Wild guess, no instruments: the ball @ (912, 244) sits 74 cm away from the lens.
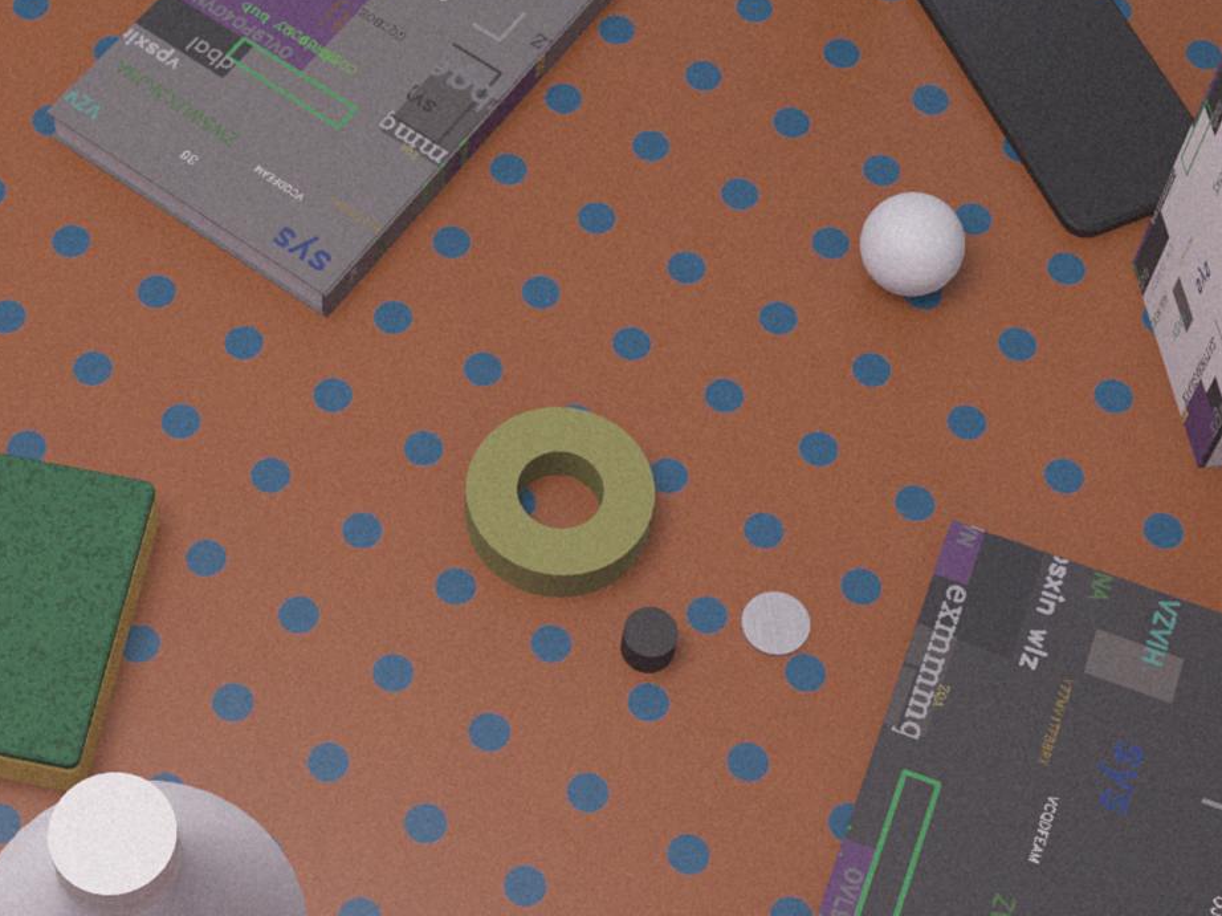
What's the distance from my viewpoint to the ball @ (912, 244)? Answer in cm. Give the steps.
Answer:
Physical size ~ 3.9 cm
Edge pixels: (875, 280), (948, 207)
Apparent size = sqrt((948 - 875)**2 + (280 - 207)**2) = 103 px
Focal length ~ 2840 px
Distance = focal length * physical size / apparent size = 2840 * 3.9 / 103 = 107.5 cm
